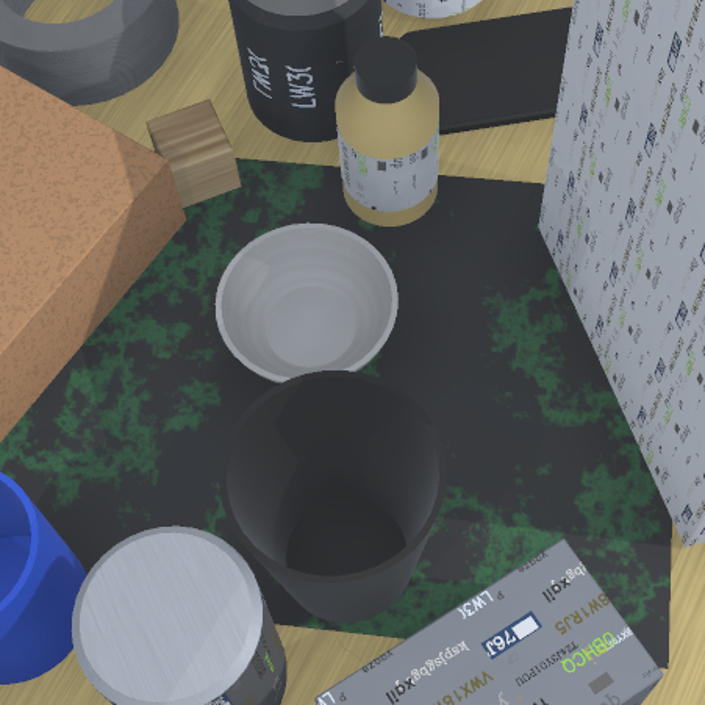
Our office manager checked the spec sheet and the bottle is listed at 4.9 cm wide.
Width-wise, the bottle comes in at 4.9 cm.
